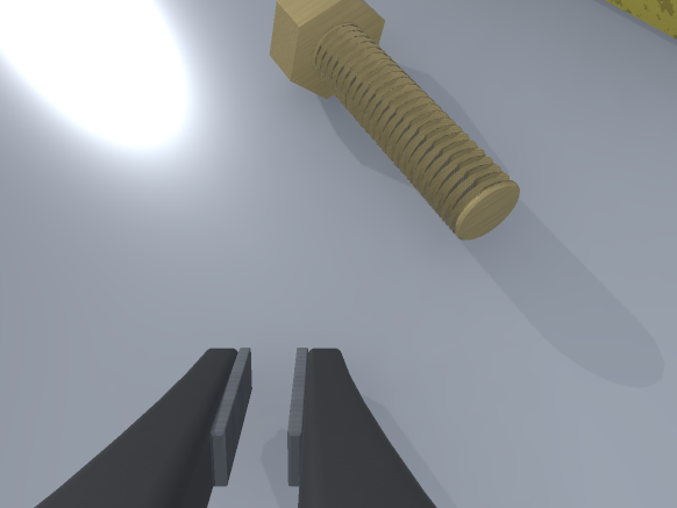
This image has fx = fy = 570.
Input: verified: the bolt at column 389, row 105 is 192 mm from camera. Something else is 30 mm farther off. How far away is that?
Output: 222 mm
